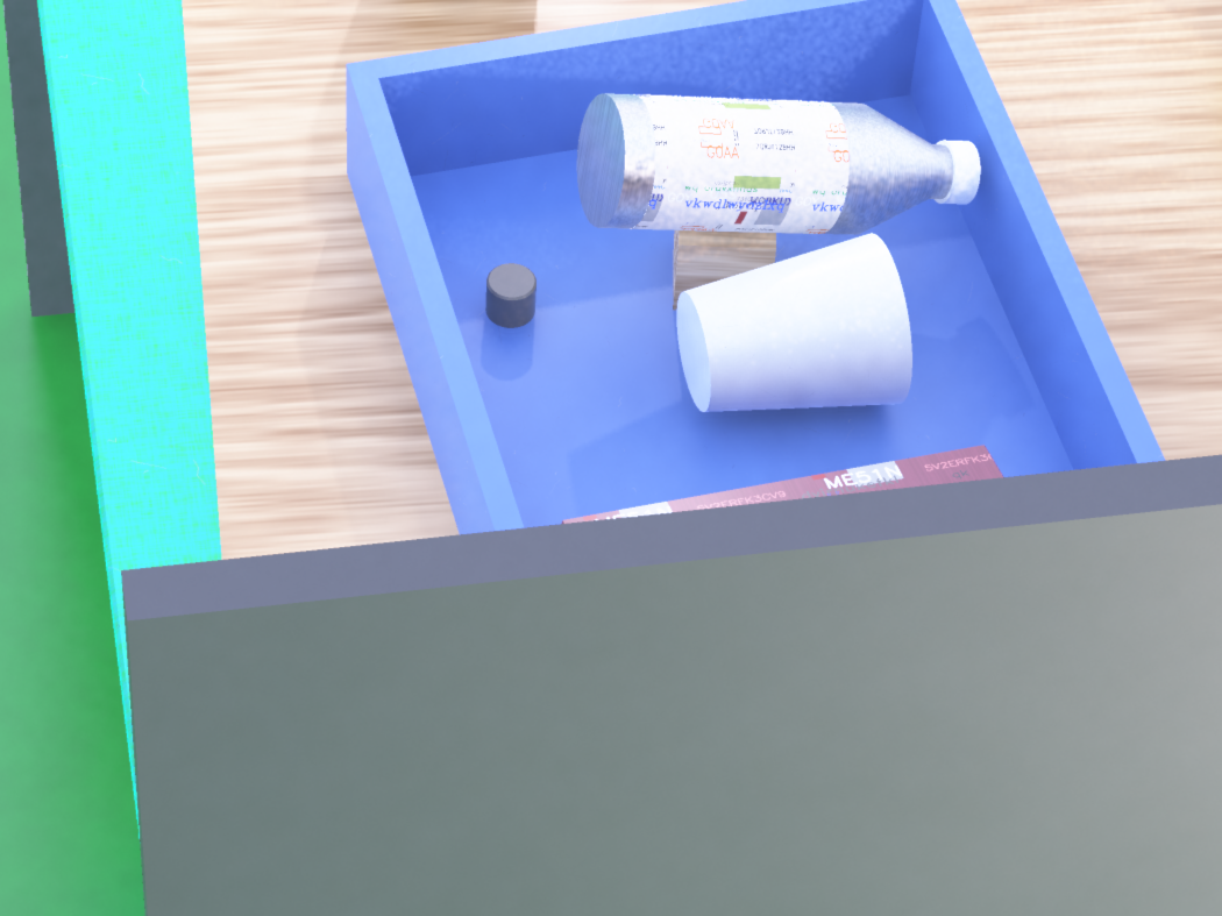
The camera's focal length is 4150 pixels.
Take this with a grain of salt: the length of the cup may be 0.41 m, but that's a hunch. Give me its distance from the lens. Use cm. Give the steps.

Real size ≈ 10.8 cm
Edge pixels: (677, 336), (908, 316)
Size in pixels = √((908 - 677)² + (336 - 316)²) = 232 px
Distance from the camera = focal length × real size / size in pixels = 4150 × 10.8 / 232 = 193.2 cm
